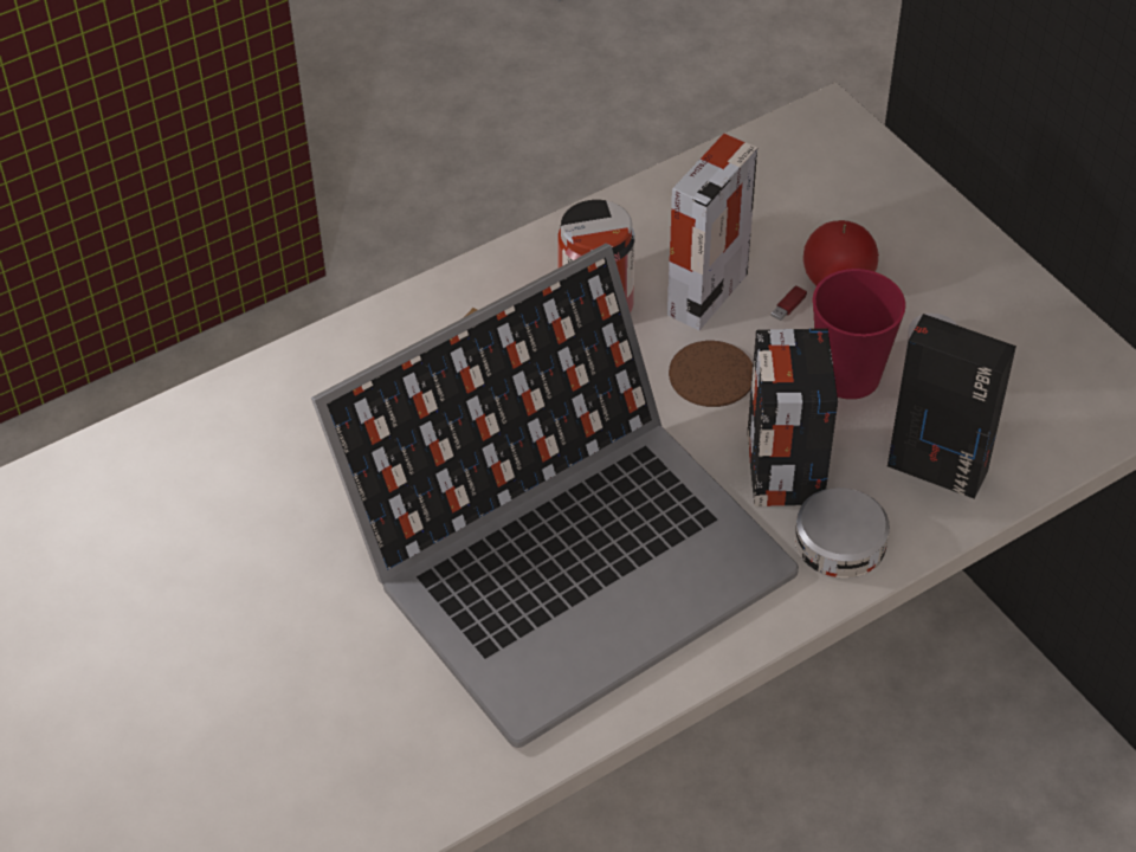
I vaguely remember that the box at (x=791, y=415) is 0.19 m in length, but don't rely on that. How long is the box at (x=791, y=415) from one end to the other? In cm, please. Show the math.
Distance from the camera ≈ 197.3 cm
Endpoints: (792, 329), (792, 504)
Size in pixels = 504 − 329 = 175 px
Focal length ≈ 2130 px
Real size = distance from the camera × size in pixels / focal length = 197.3 × 175 / 2130 = 16.2 cm
